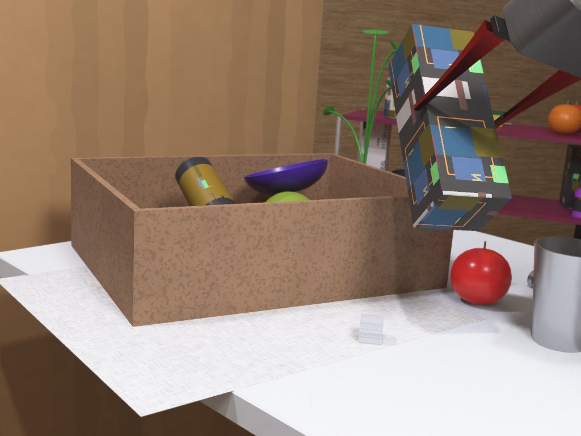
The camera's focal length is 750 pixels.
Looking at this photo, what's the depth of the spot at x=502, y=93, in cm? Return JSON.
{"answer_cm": 413}
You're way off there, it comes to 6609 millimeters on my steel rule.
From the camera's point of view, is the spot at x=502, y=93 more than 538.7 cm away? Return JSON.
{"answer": true}
